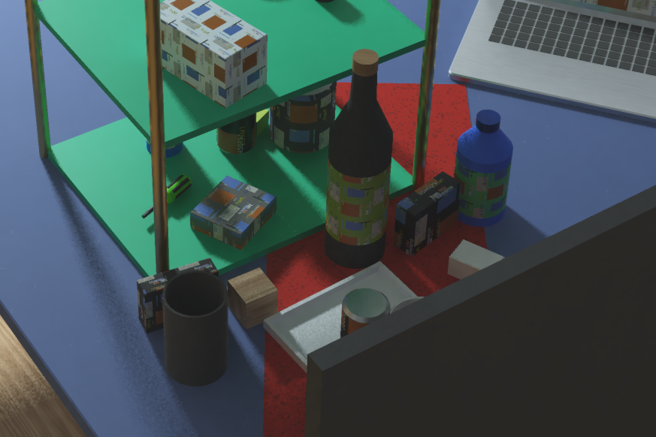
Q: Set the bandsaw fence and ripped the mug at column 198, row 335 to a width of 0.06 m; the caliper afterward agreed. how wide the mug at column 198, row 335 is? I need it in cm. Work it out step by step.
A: Actual size ≈ 6.0 cm (your figure)
So the width is 6.0 cm.
